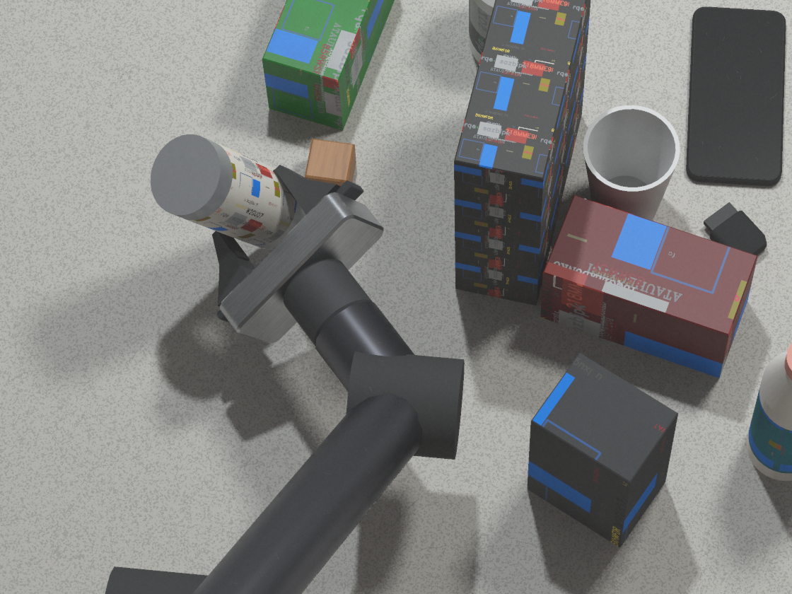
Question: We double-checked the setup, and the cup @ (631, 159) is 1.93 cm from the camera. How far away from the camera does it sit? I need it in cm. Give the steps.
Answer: 1.93 cm can't be right, so I'll go by the picture.
Actual size ≈ 6.9 cm
Opposite edges: (583, 142), (673, 172)
Size in pixels = √((673 − 583)² + (172 − 142)²) = 95 px
Focal length ≈ 2780 px
Distance = focal length × actual size / size in pixels = 2780 × 6.9 / 95 = 201.9 cm
